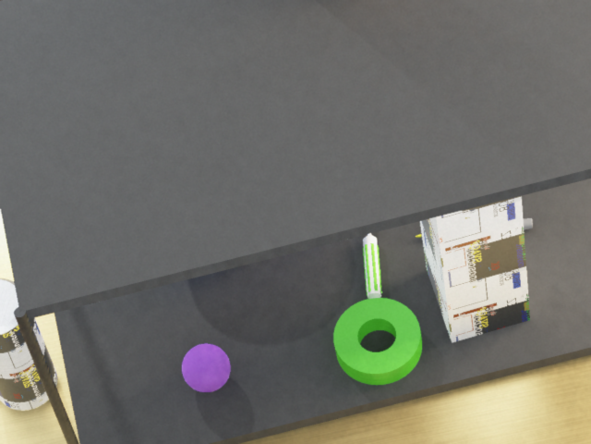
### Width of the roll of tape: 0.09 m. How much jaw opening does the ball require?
0.05 m

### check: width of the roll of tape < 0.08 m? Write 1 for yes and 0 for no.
0

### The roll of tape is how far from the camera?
The camera is 2.7 m from the roll of tape.

